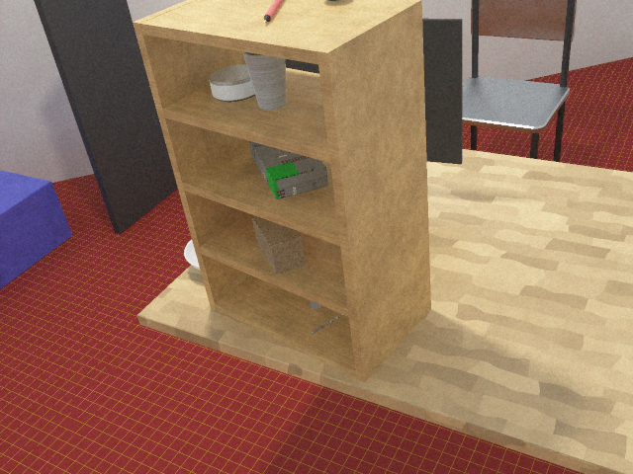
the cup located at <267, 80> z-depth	105.6 centimeters
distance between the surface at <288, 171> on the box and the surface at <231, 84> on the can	16.9 centimeters
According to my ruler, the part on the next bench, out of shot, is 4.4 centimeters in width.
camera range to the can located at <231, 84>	111.7 centimeters
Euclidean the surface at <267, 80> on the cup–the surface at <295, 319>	48.8 centimeters
